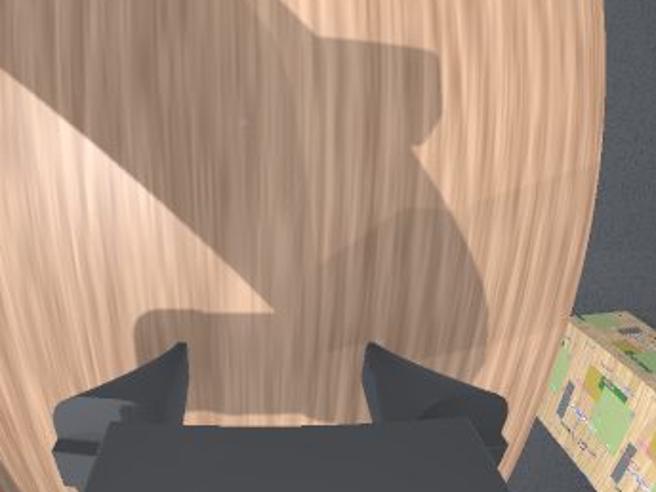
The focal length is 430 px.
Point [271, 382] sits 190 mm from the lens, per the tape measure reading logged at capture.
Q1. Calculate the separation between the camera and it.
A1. 190 mm

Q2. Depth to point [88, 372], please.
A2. 169 mm

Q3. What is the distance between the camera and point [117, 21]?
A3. 133 mm

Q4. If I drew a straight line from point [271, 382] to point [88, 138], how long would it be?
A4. 131 mm

